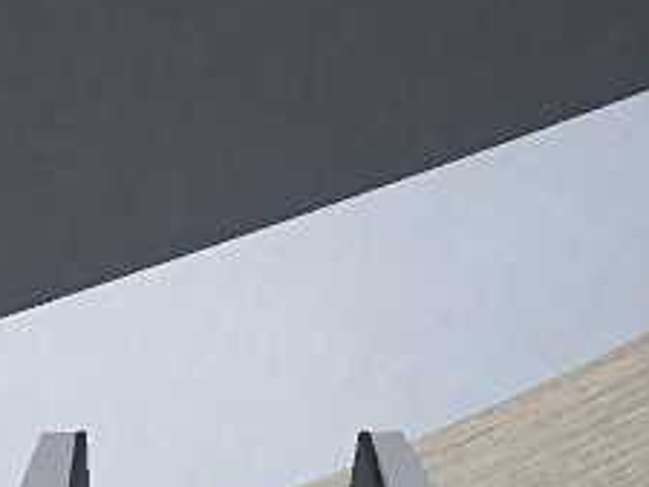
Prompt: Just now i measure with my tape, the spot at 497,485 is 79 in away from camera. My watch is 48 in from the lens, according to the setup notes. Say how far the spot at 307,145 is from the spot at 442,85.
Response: Around 1.7 in.

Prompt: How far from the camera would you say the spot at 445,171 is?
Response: Around 10.9 in.

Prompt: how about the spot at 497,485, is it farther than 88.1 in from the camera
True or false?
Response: False.

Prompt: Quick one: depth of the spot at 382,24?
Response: Around 9.1 in.

